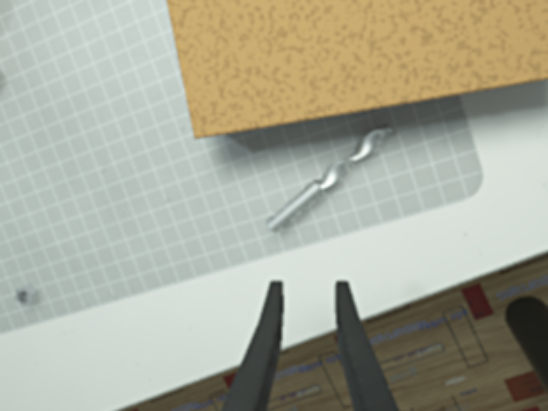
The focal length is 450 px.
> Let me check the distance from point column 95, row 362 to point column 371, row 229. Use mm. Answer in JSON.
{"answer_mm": 166}
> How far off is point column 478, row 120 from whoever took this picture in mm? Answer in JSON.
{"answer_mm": 181}
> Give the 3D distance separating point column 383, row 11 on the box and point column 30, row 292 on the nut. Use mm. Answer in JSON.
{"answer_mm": 223}
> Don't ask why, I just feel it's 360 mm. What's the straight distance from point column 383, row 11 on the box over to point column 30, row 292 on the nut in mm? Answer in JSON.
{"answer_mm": 223}
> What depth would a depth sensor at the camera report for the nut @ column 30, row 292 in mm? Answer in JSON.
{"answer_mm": 245}
